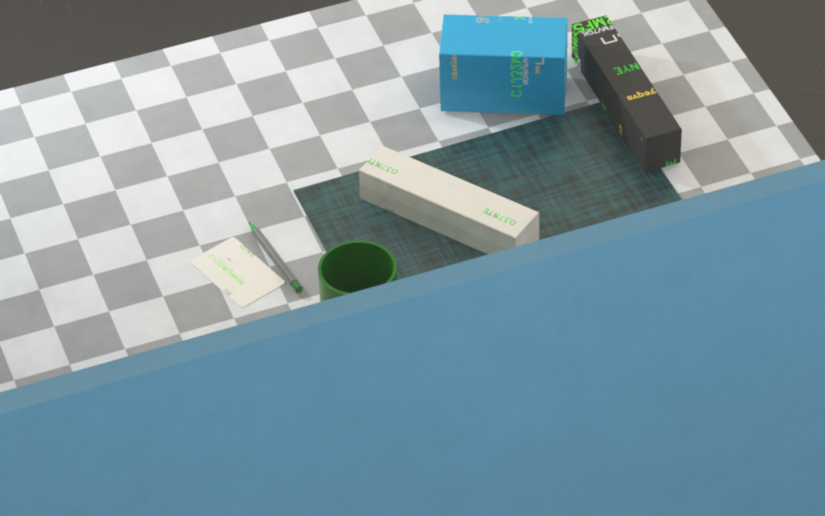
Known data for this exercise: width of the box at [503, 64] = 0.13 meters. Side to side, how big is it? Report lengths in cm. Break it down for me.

Physical span = 13.0 cm (given)
There's nothing to calculate: the width is 13.0 cm.
